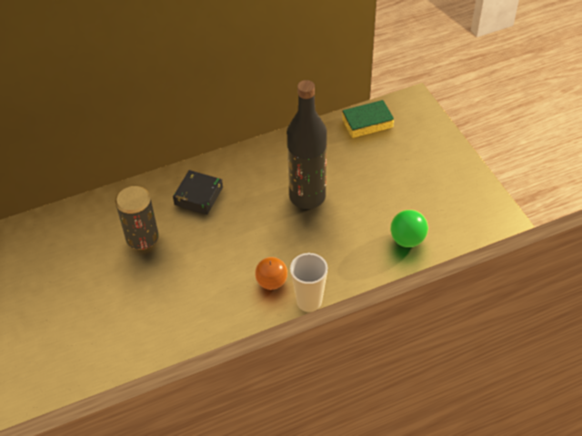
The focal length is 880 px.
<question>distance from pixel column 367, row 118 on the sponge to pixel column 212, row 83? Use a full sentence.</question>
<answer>A string stretched from pixel column 367, row 118 on the sponge to pixel column 212, row 83 would measure 0.42 meters.</answer>
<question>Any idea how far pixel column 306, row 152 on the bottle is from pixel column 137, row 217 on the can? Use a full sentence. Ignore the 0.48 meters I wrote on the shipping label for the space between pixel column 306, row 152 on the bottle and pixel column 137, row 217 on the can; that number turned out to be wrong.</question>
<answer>Measured point to point, pixel column 306, row 152 on the bottle and pixel column 137, row 217 on the can are 0.34 meters apart.</answer>
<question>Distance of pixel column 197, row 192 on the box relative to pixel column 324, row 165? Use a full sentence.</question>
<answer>The straight-line distance between pixel column 197, row 192 on the box and pixel column 324, row 165 is 0.27 meters.</answer>
